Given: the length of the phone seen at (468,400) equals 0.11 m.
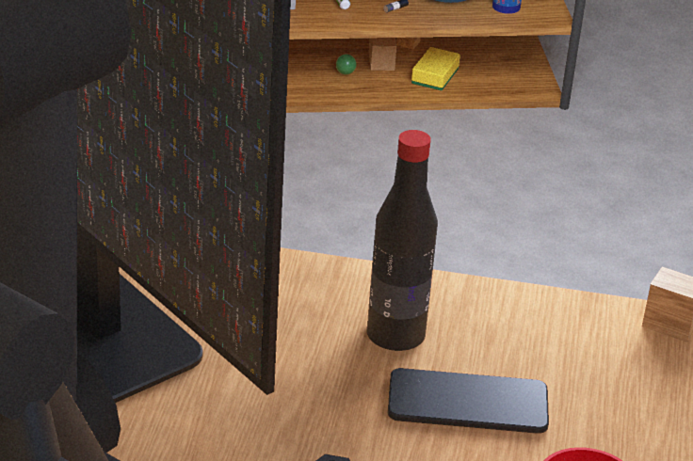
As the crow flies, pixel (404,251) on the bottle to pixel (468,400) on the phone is 0.11 m.
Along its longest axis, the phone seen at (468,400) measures 0.11 m.
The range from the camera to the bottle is 1.22 m.
